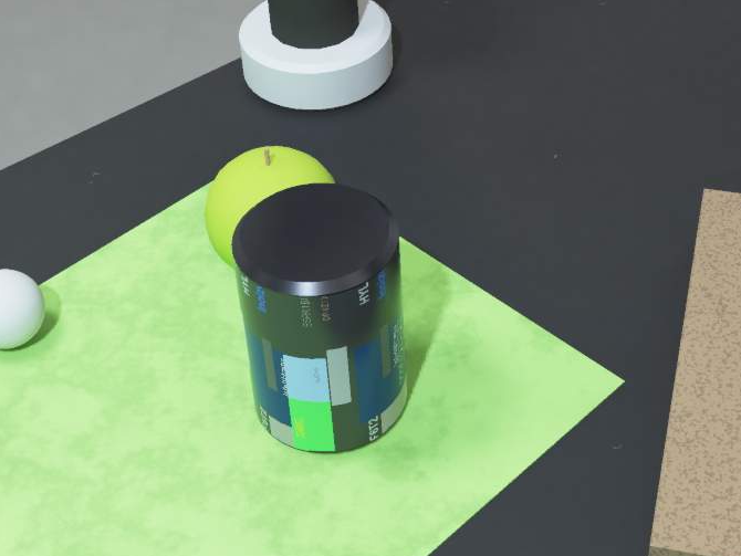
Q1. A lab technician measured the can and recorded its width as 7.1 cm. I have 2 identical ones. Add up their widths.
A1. 14.2 cm

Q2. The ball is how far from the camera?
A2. 71.3 cm

